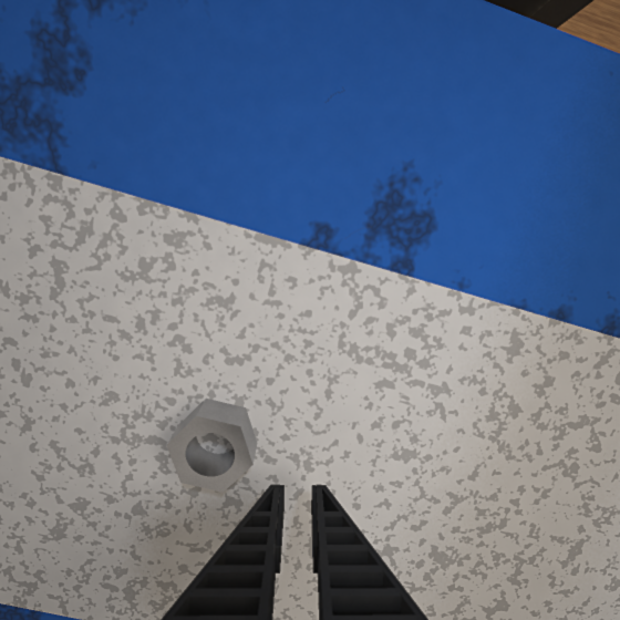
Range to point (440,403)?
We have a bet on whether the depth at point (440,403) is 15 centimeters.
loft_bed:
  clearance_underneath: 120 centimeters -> 18 centimeters
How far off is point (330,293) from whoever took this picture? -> 16.8 centimeters
